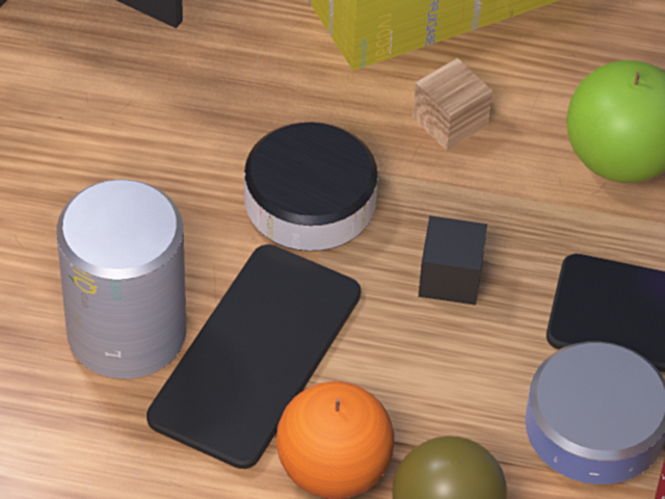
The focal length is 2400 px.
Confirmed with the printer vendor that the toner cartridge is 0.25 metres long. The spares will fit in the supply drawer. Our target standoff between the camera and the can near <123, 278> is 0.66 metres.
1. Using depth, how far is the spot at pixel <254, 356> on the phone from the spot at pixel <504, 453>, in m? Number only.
0.16
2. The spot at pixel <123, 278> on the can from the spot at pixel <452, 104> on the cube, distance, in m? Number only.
0.29
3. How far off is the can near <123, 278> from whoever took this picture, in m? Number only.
1.38
